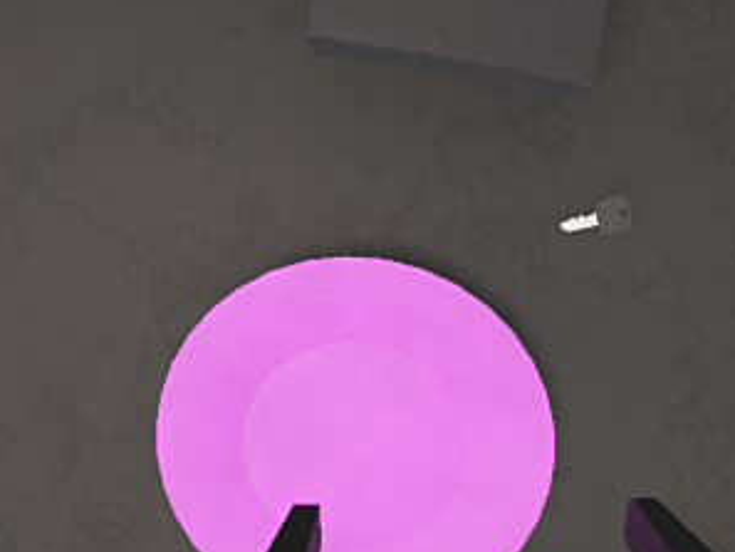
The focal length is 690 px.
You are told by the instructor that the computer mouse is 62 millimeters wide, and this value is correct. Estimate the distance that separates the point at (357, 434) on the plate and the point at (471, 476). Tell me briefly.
Looks like 73 millimeters.

